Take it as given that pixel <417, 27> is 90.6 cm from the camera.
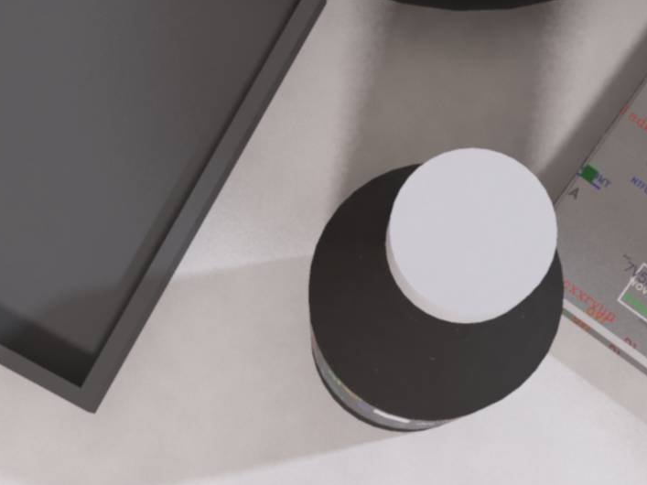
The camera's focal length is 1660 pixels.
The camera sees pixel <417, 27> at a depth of 90.6 cm.
